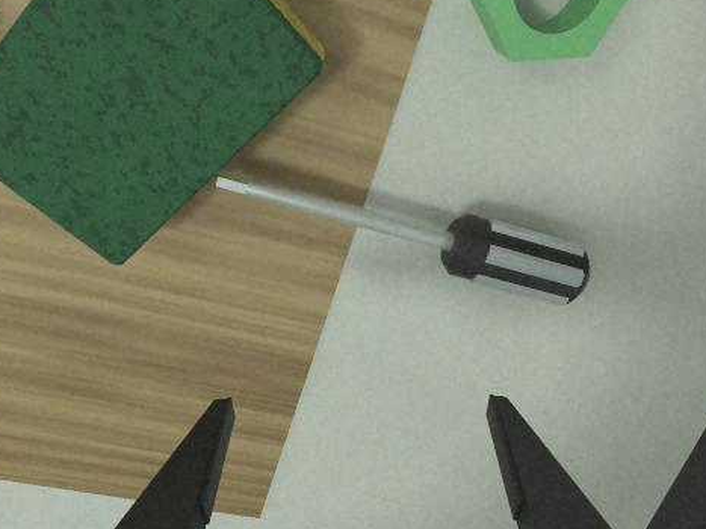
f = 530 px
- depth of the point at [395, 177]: 19 centimetres
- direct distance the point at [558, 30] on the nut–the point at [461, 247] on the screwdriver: 7.1 centimetres
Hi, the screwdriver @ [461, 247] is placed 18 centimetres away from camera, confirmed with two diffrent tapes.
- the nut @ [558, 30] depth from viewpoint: 15 centimetres
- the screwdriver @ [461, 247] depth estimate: 18 centimetres
